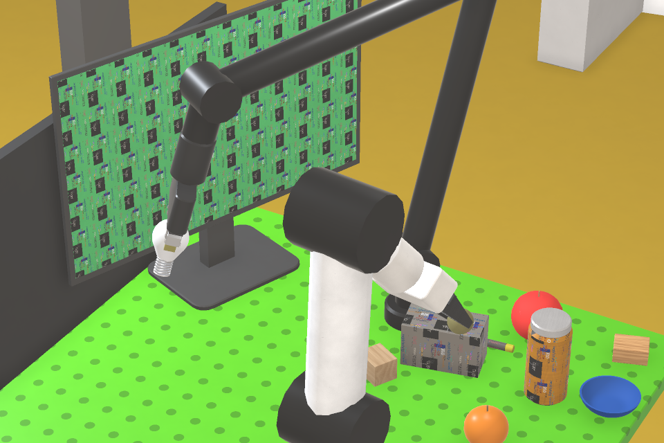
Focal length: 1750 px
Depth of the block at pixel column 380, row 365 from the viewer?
2.68 m
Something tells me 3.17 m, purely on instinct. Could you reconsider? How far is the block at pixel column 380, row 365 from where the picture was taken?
2.68 m
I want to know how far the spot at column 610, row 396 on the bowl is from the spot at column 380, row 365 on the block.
0.35 m
